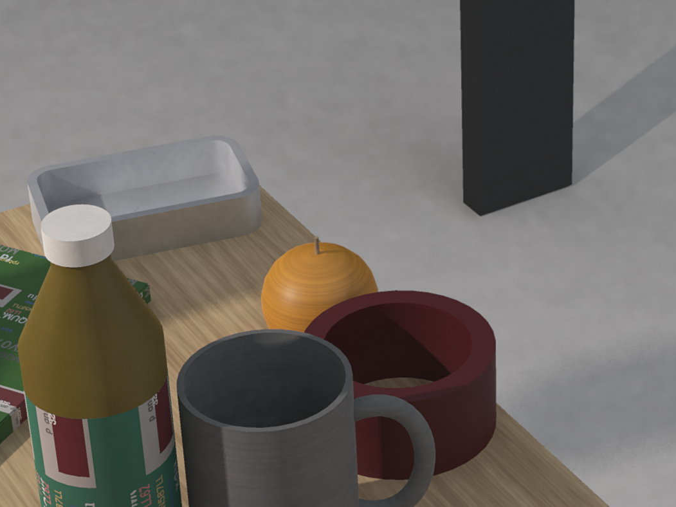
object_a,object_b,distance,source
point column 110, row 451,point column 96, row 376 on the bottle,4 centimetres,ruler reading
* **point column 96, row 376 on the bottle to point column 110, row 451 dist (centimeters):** 4
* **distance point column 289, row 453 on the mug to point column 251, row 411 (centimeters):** 8
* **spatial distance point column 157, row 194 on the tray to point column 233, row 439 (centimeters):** 39
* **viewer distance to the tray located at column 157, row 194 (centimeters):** 133
